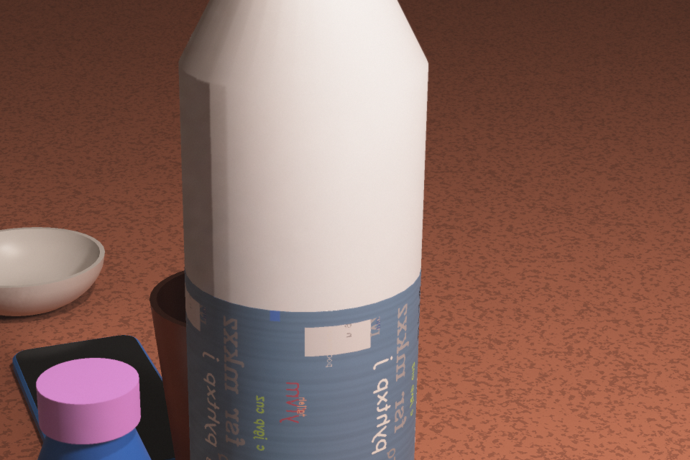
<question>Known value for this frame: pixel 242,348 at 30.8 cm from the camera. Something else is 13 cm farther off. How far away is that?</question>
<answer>43.8 cm</answer>
